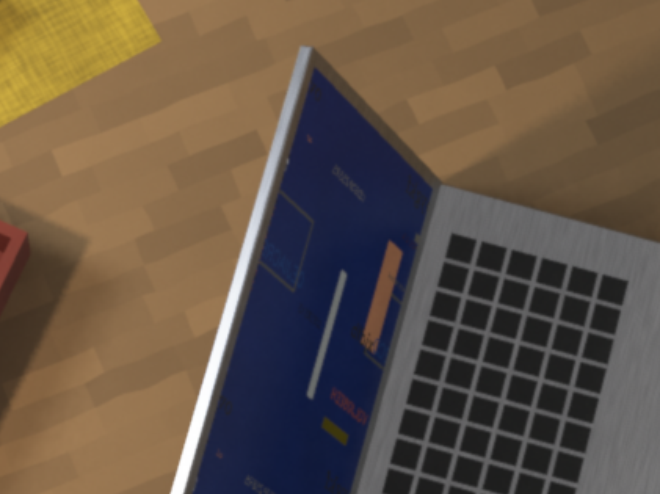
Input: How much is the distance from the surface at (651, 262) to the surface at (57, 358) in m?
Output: About 0.4 meters.
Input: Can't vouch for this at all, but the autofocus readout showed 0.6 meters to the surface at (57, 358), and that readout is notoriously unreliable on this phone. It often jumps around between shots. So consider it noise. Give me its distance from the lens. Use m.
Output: About 1.8 meters.
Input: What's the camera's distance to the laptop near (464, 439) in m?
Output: About 1.8 meters.
